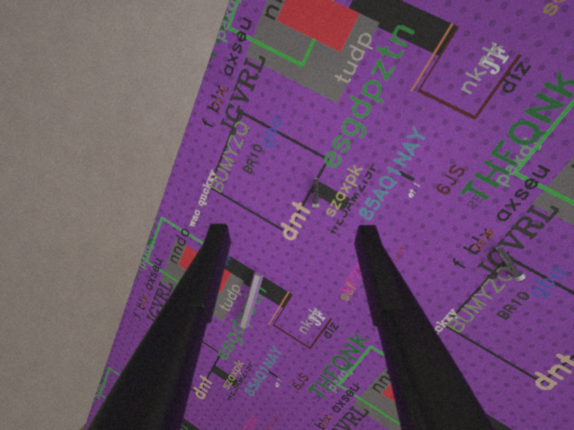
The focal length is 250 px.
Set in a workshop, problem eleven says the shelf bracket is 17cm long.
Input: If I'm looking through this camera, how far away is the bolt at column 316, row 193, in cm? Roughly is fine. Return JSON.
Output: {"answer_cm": 20}
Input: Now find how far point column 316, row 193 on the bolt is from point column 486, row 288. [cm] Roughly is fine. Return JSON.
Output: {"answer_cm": 14}
